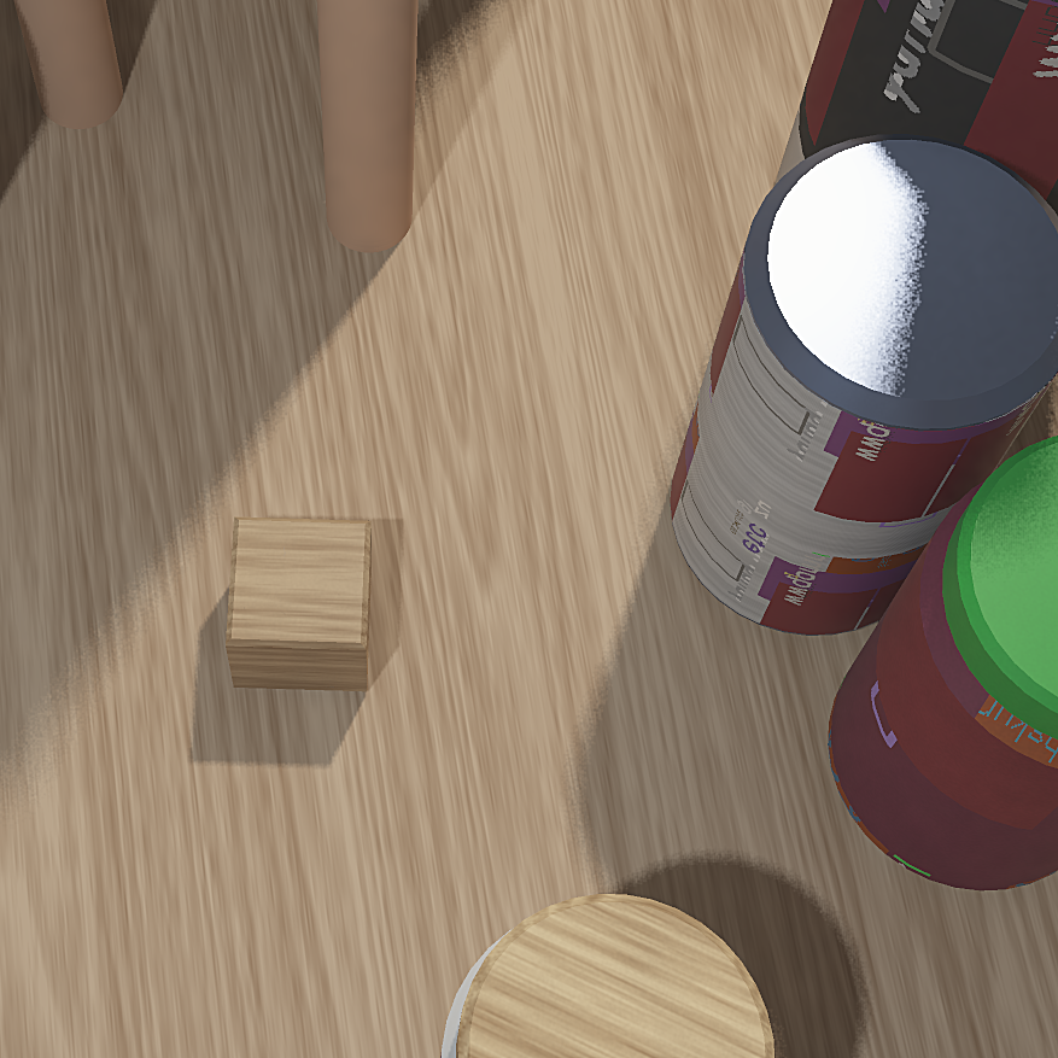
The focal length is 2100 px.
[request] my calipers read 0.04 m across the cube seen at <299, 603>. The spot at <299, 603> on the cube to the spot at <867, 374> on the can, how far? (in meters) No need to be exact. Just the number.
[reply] 0.18
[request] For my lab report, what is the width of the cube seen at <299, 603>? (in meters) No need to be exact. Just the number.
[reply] 0.04
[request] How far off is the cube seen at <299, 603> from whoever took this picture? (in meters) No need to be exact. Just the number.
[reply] 0.6
